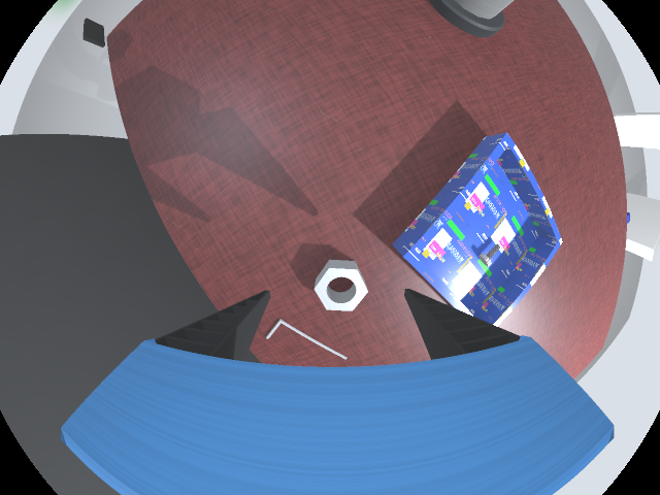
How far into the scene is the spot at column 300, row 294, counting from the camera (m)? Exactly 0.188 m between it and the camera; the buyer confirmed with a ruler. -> 0.188
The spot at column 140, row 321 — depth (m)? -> 0.267
